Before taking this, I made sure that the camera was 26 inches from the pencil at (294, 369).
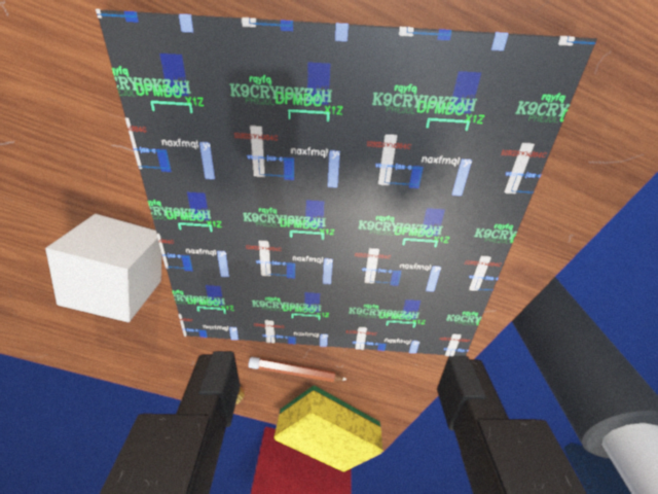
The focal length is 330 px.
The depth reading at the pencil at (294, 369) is 26 inches.
